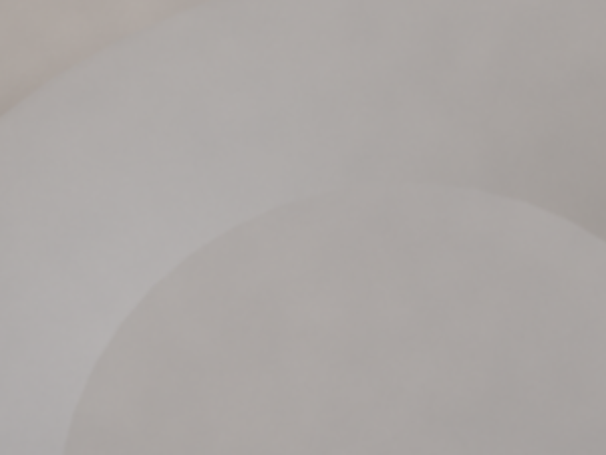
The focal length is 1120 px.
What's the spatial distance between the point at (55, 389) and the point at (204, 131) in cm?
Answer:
Measured point to point, the point at (55, 389) and the point at (204, 131) are 4.5 cm apart.
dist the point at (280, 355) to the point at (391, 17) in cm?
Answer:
A string stretched from the point at (280, 355) to the point at (391, 17) would measure 5.7 cm.
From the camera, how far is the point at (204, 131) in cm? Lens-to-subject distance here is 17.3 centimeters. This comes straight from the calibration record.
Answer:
In camera coordinates, the point at (204, 131) has a depth of 17.3 cm.
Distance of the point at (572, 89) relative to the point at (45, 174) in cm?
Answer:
As the crow flies, the point at (45, 174) to the point at (572, 89) is 8 cm.
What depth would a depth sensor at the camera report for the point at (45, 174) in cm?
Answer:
The point at (45, 174) has a depth from the camera of 16.9 cm.
